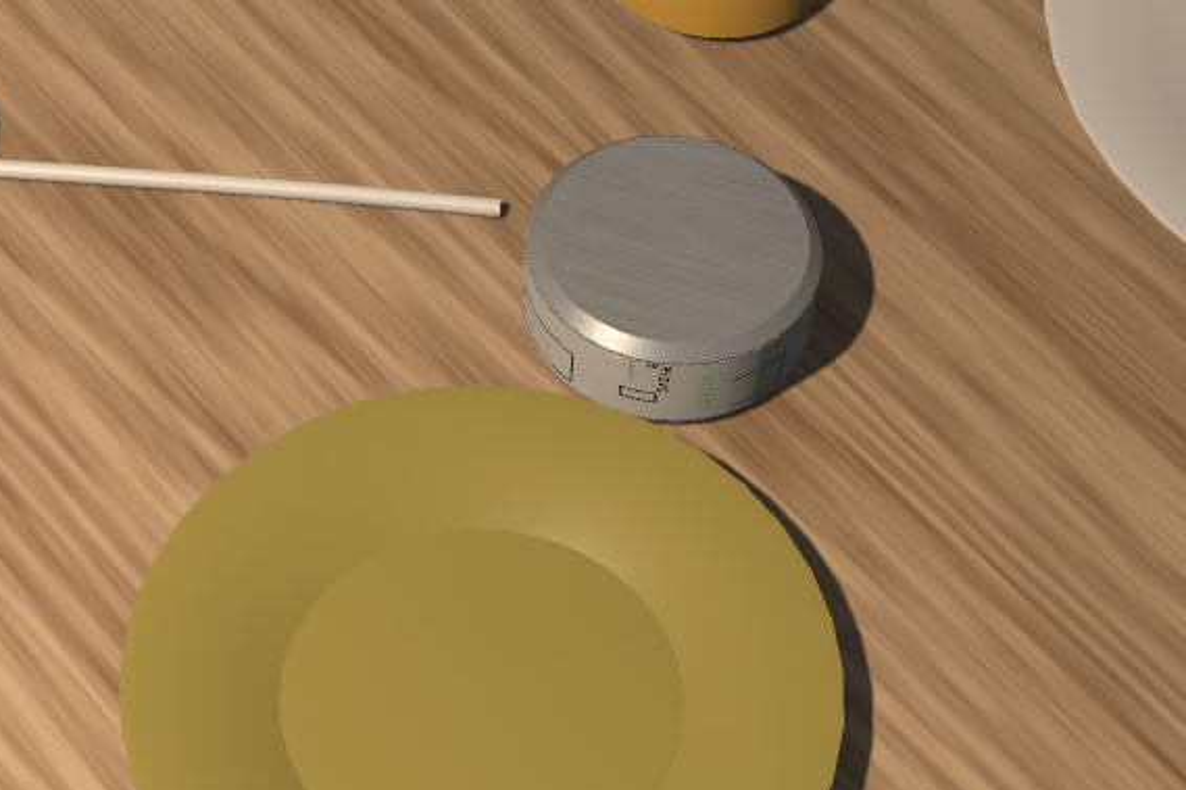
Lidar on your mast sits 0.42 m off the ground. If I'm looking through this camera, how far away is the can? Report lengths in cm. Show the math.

Actual size ≈ 8.3 cm
Edges: (523, 270), (816, 286)
Size in pixels = √((816 - 523)² + (286 - 270)²) = 293 px
Focal length ≈ 2710 px
Depth = focal length · actual size / size in pixels = 2710 · 8.3 / 293 = 76.8 cm
